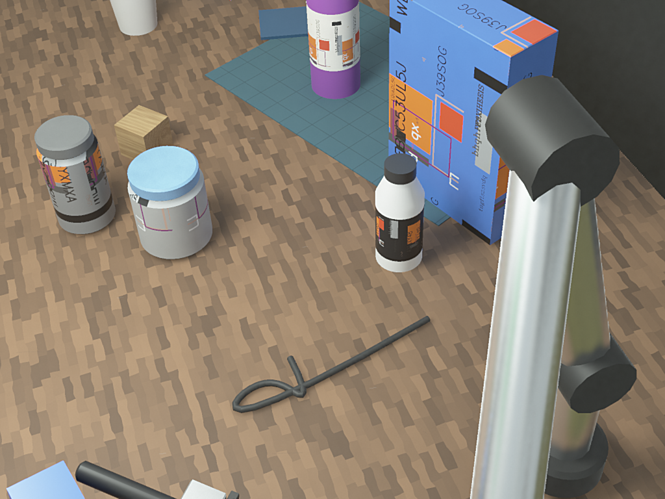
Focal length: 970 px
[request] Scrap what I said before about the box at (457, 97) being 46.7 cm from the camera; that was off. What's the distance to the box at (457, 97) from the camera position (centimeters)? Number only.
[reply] 90.7
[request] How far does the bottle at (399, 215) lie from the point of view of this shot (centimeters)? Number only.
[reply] 90.8
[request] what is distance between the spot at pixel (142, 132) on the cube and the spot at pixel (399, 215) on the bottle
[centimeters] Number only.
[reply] 32.9
